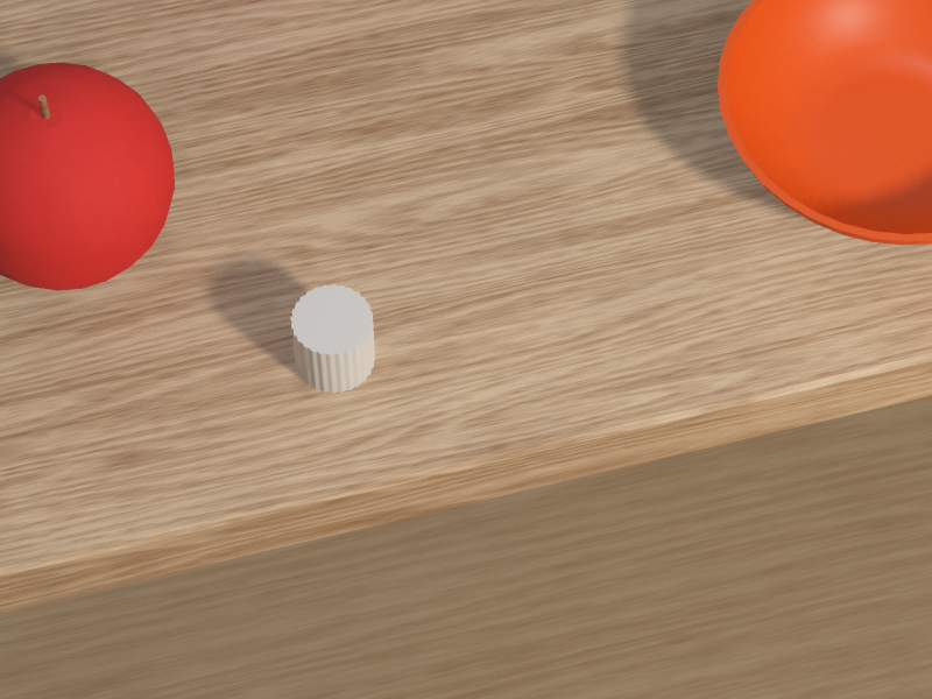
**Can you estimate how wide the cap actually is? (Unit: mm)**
Close to 27 millimeters.

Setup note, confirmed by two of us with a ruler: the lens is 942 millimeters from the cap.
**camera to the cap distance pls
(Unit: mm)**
That's given as 942 millimeters.

